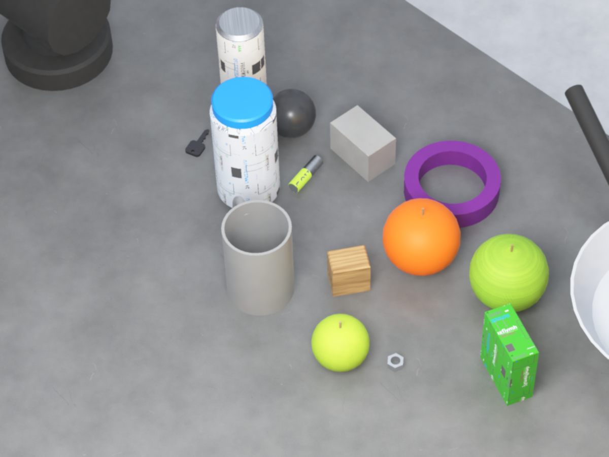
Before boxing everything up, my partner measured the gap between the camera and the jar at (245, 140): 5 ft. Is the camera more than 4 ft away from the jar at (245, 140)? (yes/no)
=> yes
